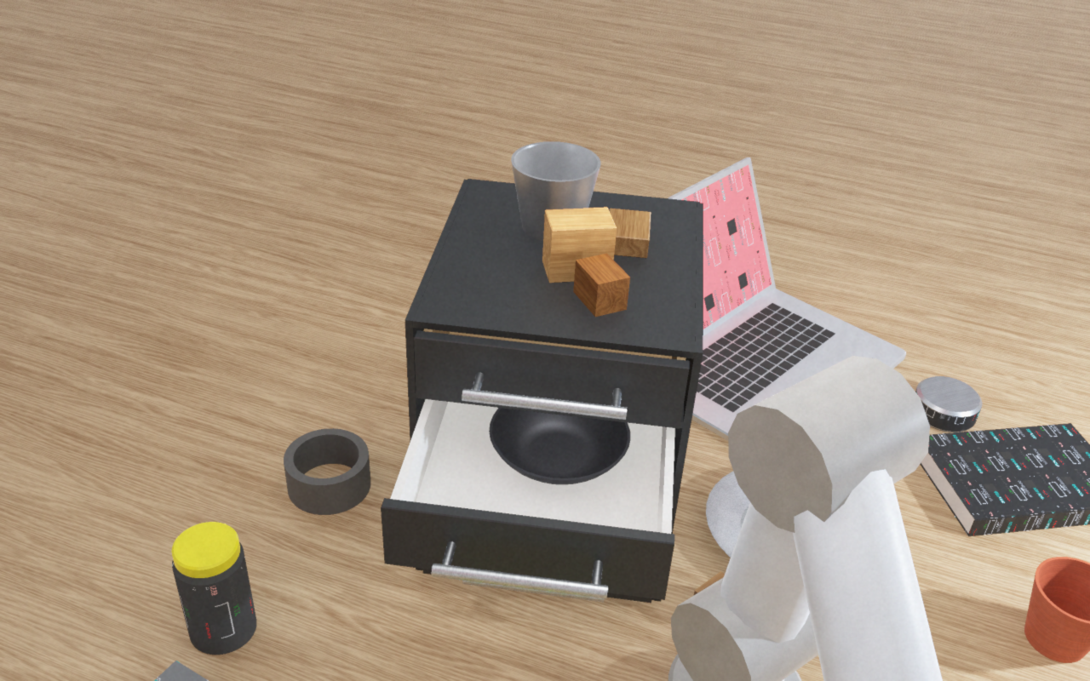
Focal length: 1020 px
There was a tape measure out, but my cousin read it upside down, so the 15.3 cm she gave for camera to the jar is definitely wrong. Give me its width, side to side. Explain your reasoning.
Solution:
Depth ≈ 98.1 cm
Opposite edges: (179, 595), (248, 581)
Apparent size = √((248 − 179)² + (595 − 581)²) = 70 px
Actual size = depth × apparent size / focal length = 98.1 × 70 / 1020 = 6.7 cm
